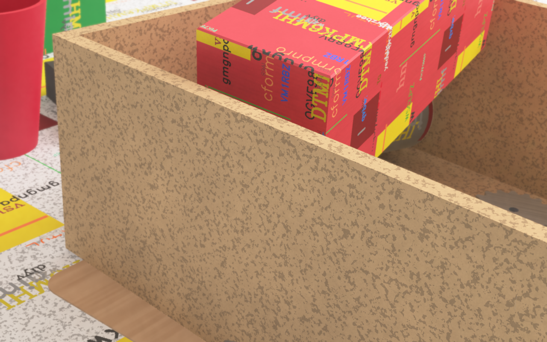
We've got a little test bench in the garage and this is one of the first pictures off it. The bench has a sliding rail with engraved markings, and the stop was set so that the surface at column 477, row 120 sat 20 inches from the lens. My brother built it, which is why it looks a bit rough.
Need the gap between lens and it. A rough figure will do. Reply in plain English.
Depth: 20 inches.

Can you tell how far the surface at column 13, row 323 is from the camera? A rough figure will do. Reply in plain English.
That's 15 inches.

